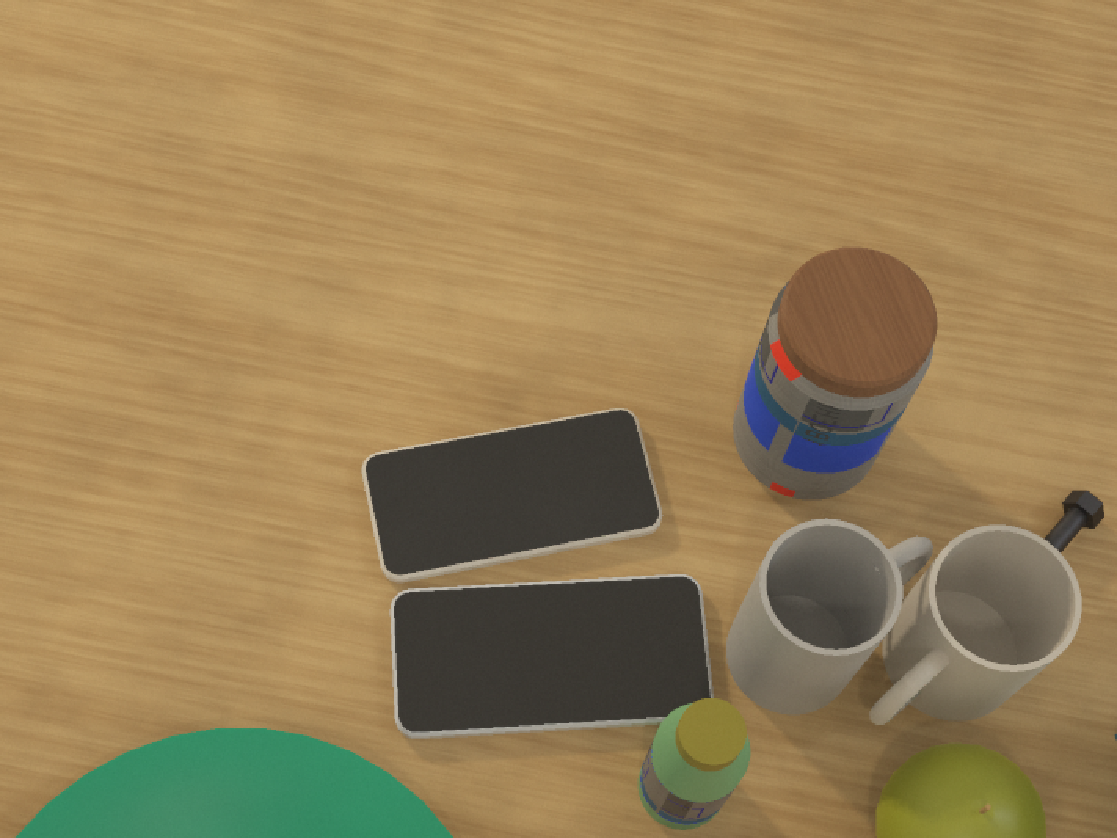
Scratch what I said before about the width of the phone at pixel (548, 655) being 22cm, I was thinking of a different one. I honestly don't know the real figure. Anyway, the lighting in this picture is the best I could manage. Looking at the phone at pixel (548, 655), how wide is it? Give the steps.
Depth ~ 85.0 cm
Edges: (546, 582), (555, 730)
Size in pixels = sqrt((555 - 546)**2 + (730 - 582)**2) = 148 px
Focal length ~ 1670 px
Actual size = depth * size in pixels / focal length = 85.0 * 148 / 1670 = 7.5 cm
